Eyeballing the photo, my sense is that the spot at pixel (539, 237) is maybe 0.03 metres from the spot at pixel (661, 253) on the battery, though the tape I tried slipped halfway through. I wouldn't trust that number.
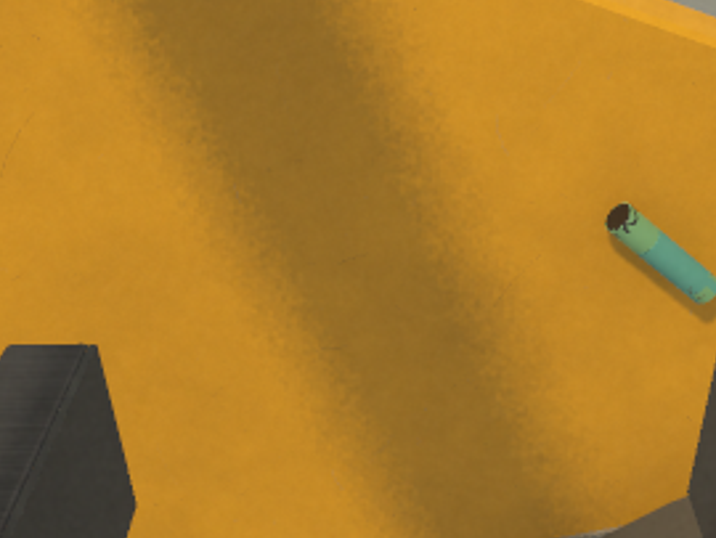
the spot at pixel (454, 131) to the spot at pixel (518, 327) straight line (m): 0.08
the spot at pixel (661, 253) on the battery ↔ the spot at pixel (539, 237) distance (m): 0.04
